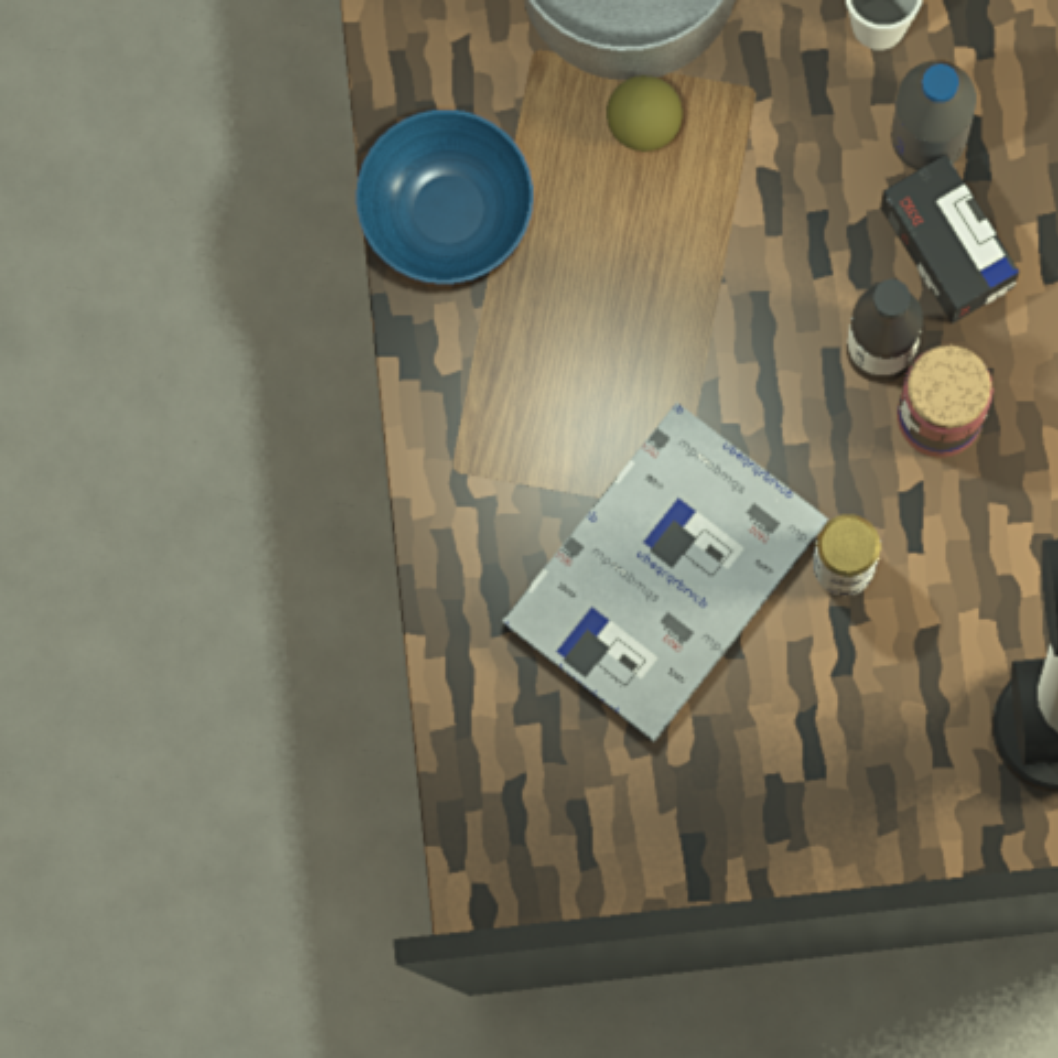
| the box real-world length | 0.13 m. |
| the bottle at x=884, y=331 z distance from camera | 3.33 m. |
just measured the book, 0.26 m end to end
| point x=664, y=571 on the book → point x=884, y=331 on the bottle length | 0.32 m. |
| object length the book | 0.26 m. |
